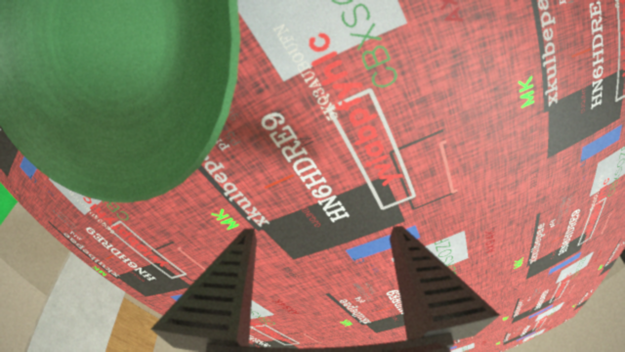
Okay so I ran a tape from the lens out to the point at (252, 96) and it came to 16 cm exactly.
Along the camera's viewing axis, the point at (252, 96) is 16 cm out.
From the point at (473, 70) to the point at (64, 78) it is 26.9 cm.
